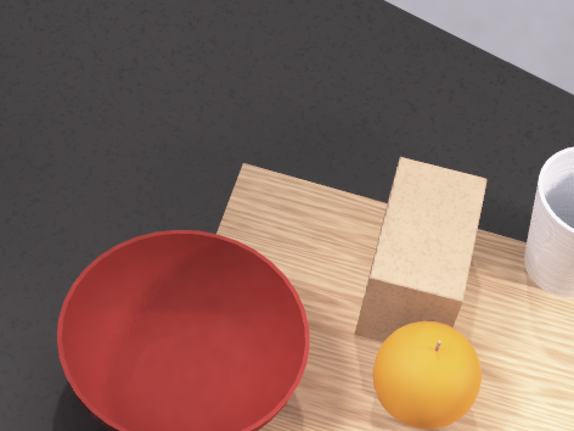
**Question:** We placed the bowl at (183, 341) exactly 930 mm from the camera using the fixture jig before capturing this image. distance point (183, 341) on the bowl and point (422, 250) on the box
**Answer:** around 178 mm

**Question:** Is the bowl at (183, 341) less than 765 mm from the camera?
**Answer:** nope

